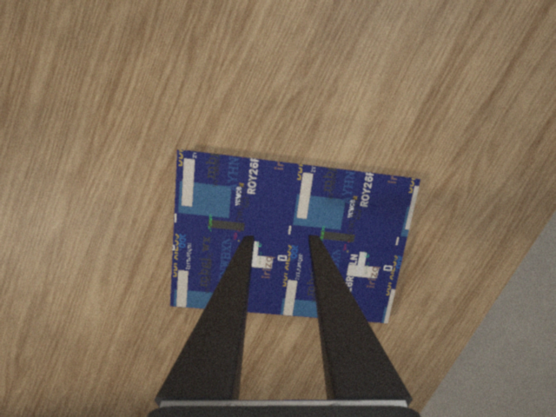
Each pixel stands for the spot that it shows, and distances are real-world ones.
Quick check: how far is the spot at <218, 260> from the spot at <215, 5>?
About 0.205 meters.

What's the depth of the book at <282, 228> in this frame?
About 0.241 meters.

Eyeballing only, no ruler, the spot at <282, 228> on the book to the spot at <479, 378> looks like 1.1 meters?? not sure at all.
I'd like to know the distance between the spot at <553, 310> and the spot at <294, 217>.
About 1.605 meters.

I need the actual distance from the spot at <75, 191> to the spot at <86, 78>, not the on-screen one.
About 0.093 meters.

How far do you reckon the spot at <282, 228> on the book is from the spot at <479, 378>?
About 1.579 meters.

